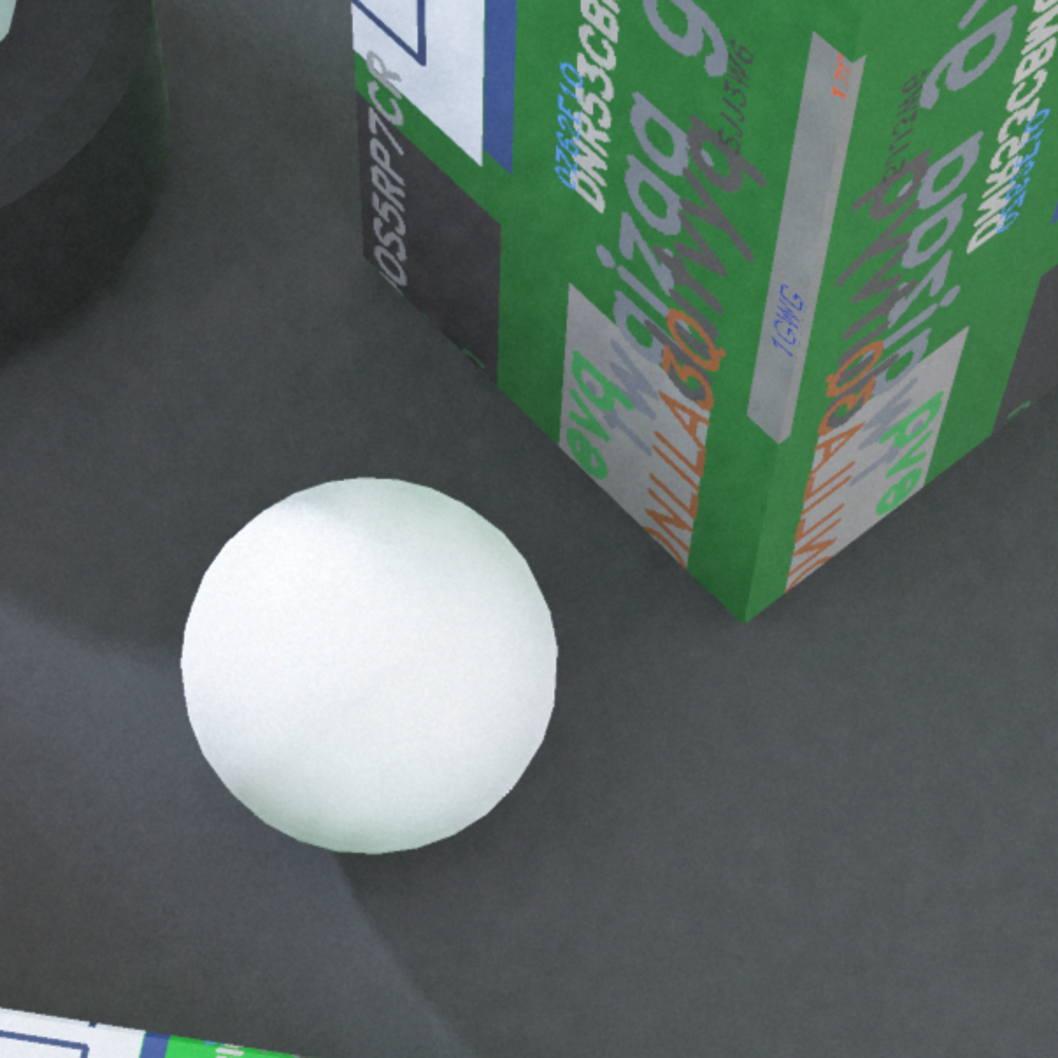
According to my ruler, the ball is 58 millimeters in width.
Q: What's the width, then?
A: 58 millimeters
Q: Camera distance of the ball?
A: 397 millimeters
